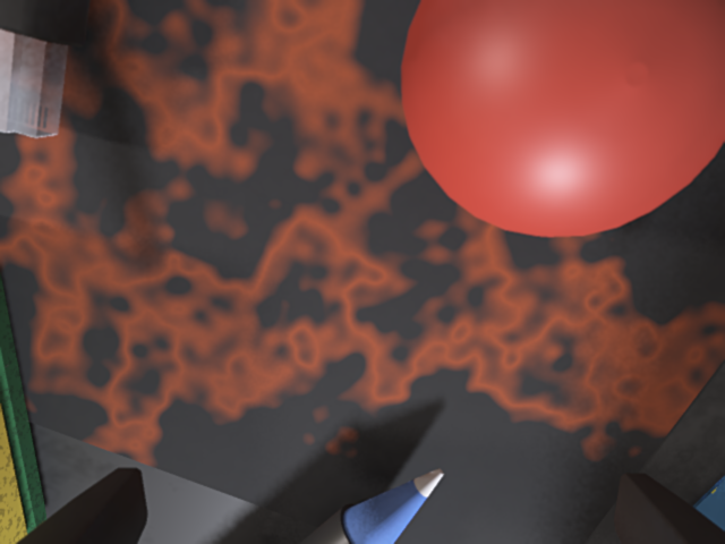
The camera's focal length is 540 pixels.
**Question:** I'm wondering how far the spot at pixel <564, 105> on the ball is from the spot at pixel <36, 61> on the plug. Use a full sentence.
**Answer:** The direct distance between the spot at pixel <36, 61> on the plug and the spot at pixel <564, 105> on the ball works out to 7.7cm.

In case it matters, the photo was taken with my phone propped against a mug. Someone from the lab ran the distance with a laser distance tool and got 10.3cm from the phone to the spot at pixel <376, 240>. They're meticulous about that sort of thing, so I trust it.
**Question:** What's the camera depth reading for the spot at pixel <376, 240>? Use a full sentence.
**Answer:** The range from the camera to the spot at pixel <376, 240> is 10.3cm.

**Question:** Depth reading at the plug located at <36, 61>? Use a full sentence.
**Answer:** The z-distance from the camera to the plug located at <36, 61> is 8.3cm.

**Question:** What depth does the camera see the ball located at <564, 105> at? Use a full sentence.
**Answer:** The depth at the ball located at <564, 105> is 5.5cm.

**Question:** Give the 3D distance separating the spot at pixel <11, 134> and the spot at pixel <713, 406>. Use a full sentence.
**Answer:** The segment joining the spot at pixel <11, 134> and the spot at pixel <713, 406> has a length of 14.9cm.

